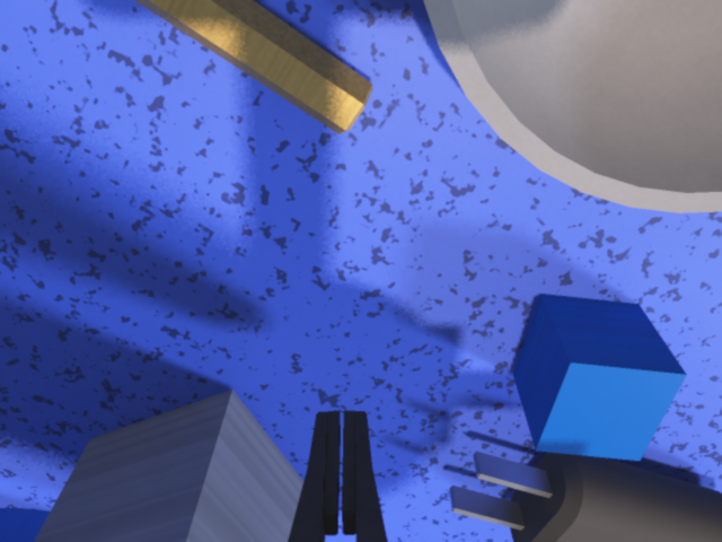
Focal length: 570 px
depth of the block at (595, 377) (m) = 0.098
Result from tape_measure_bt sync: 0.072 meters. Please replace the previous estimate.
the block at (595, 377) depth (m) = 0.072
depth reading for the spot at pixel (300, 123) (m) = 0.072
